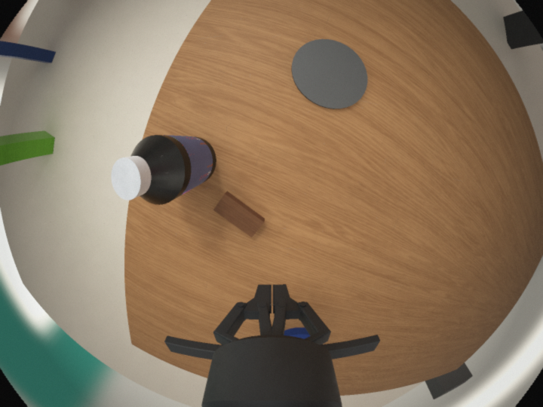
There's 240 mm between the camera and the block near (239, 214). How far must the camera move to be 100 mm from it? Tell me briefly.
It works out to 140 mm.
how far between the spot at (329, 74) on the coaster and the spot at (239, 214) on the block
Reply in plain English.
Straight-line distance, the spot at (329, 74) on the coaster to the spot at (239, 214) on the block: 207 mm.
